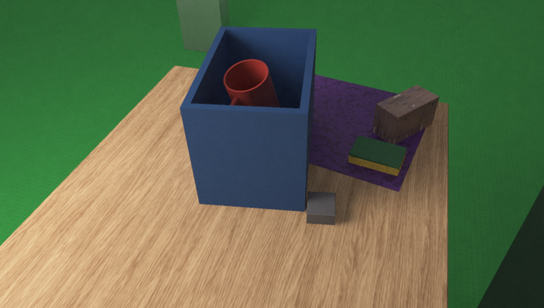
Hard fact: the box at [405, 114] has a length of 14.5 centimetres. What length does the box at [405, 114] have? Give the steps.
True size: about 14.5 cm, as given
No estimate is needed, so the answer is 14.5 cm.
